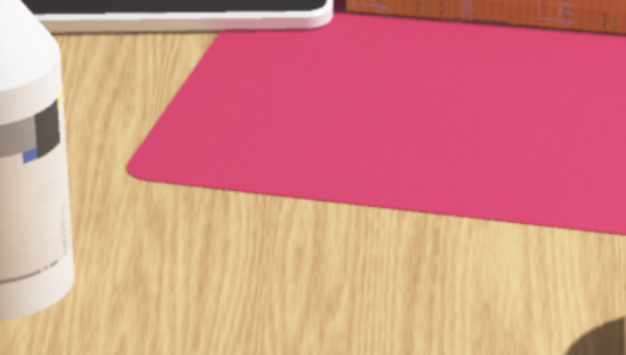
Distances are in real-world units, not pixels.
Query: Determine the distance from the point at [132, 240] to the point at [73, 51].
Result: 0.16 m
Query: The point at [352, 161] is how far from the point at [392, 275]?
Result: Just about 0.09 m.
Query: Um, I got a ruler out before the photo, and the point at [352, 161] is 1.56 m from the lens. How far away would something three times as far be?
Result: That would be 4.68 m.
